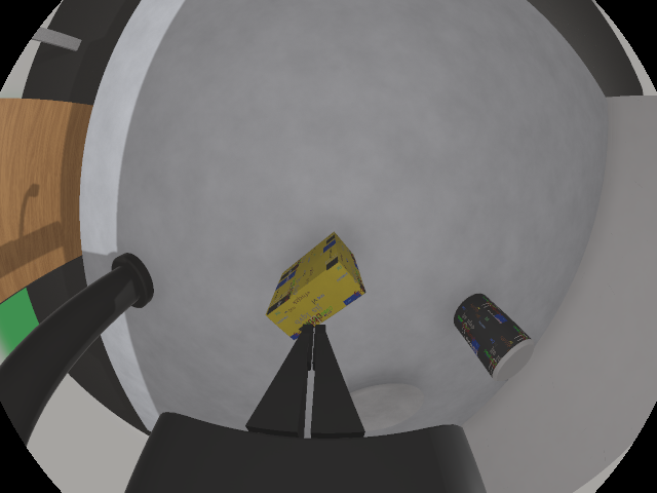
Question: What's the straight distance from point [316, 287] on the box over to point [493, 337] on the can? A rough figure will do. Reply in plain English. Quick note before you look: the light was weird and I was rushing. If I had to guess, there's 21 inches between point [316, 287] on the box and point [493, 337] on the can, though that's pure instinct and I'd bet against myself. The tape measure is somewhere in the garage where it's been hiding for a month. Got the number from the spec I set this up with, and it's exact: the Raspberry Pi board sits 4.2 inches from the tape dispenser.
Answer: Measured point to point, point [316, 287] on the box and point [493, 337] on the can are 8 inches apart.

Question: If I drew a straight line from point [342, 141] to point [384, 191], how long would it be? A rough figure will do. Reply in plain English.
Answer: Measured point to point, point [342, 141] and point [384, 191] are 3 inches apart.

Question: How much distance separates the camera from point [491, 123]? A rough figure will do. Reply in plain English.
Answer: The camera depth at point [491, 123] is 8 inches.

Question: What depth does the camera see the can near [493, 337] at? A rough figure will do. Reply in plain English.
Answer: The camera is separated from the can near [493, 337] by 8 inches.

